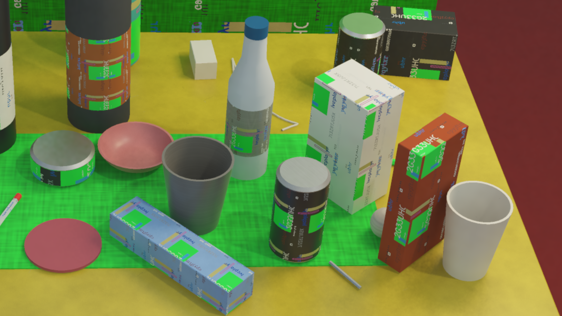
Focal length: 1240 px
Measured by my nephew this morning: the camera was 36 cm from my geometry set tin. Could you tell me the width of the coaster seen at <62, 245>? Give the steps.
Depth ≈ 153.5 cm
Edge pixels: (24, 245), (101, 245)
Size in the image = 101 - 24 = 77 px
Physical size = depth × size in the image / focal length = 153.5 × 77 / 1240 = 9.5 cm
